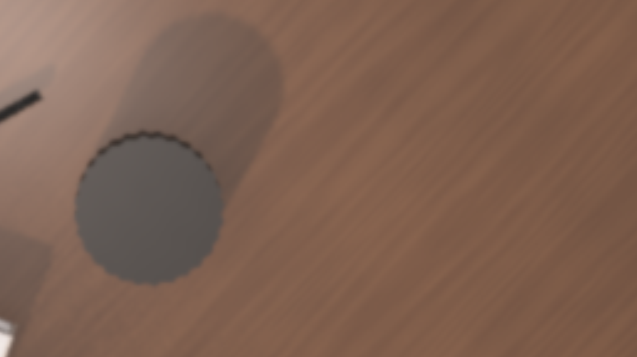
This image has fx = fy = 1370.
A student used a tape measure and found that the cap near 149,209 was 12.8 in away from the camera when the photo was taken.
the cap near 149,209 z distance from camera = 12.8 in
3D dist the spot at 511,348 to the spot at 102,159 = 4.6 in
